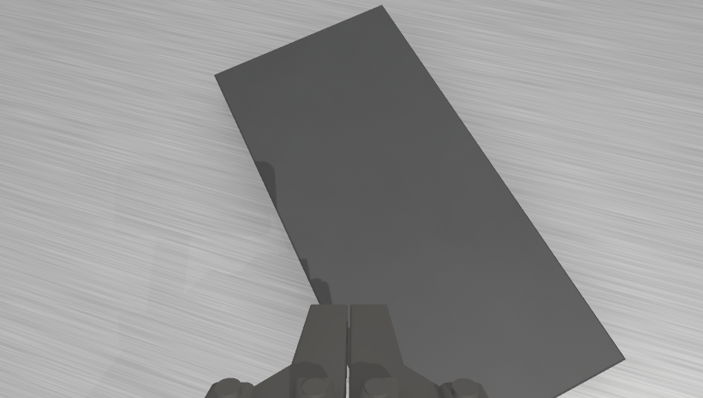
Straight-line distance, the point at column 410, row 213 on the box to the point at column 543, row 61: 12.8 centimetres.
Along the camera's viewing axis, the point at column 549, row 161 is 26.5 centimetres out.
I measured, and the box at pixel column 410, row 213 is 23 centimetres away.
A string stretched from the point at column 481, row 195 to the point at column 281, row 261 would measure 9.7 centimetres.
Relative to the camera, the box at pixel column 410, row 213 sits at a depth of 23 centimetres.
